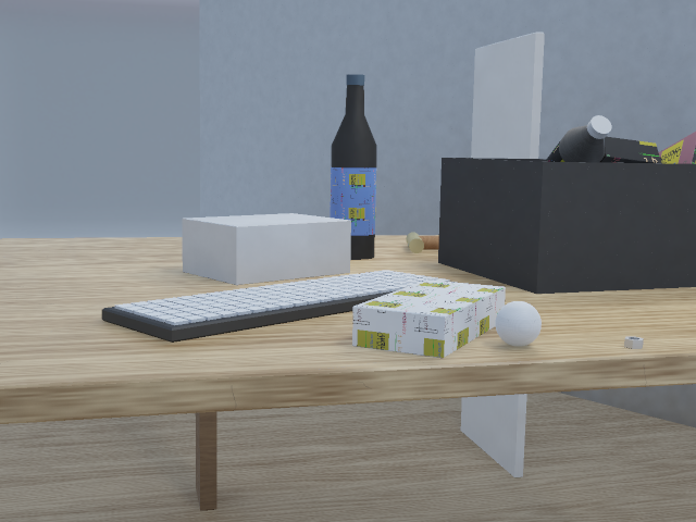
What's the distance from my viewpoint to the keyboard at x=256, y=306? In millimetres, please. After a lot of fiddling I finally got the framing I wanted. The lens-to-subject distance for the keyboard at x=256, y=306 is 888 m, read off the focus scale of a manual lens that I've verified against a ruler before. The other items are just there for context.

About 888 millimetres, going by the photo. Is 888 m a typo?

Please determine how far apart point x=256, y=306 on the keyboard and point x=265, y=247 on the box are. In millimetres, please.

Somewhere around 263 millimetres.

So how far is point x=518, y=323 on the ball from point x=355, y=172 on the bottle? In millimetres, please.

That's roughly 645 millimetres.

